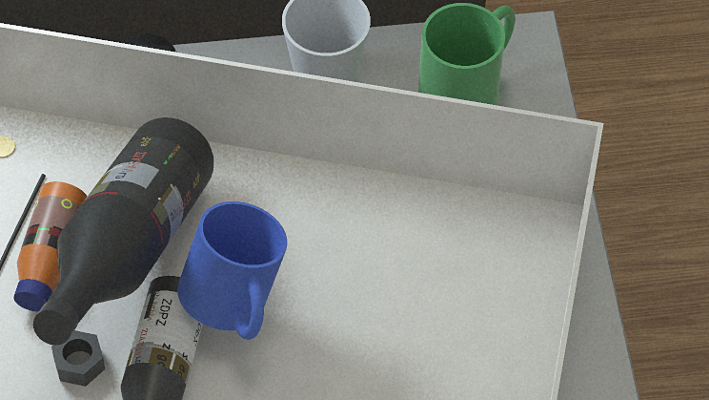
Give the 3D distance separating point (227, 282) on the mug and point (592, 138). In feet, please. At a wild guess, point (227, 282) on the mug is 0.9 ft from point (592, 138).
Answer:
1.1 ft
